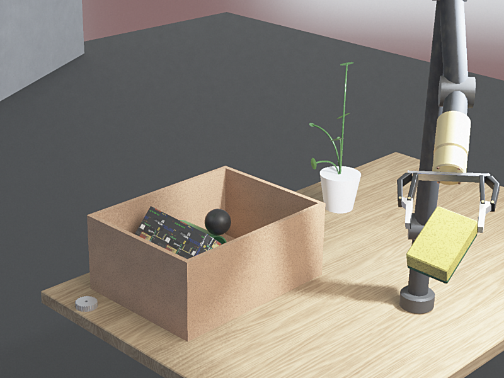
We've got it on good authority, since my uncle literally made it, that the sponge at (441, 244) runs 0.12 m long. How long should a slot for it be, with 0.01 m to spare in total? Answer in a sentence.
That would be 0.13 m.
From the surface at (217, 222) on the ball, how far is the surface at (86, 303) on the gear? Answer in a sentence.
In the real scene, the surface at (217, 222) on the ball and the surface at (86, 303) on the gear are separated by 0.34 m, point to point.
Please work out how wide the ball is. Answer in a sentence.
Measured across, the ball comes to 0.06 m.
